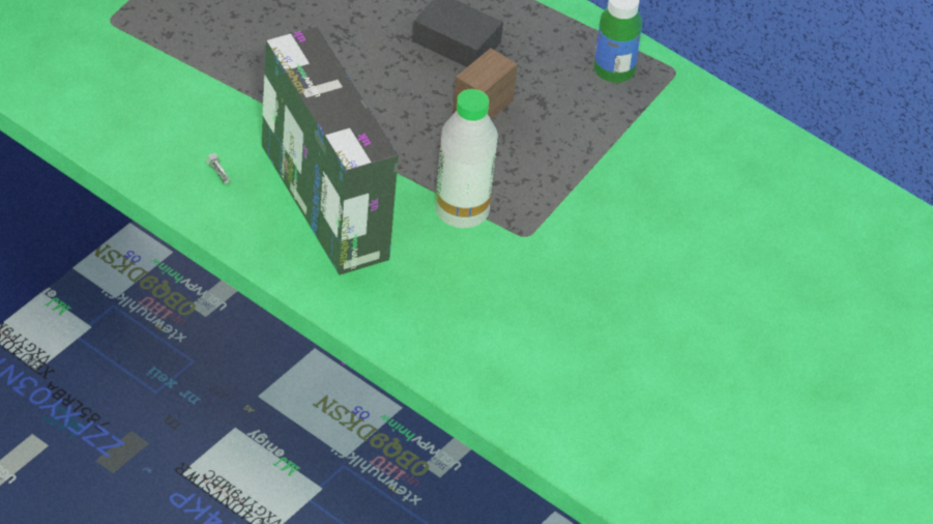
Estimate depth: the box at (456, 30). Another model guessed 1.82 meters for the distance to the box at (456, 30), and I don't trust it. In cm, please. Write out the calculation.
Actual span ~ 8.5 cm
Edge pixels: (419, 13), (494, 49)
Apparent span = sqrt((494 - 419)**2 + (49 - 13)**2) = 83 px
Focal length ~ 3770 px
Distance from the camera = focal length * actual span / apparent span = 3770 * 8.5 / 83 = 386.1 cm
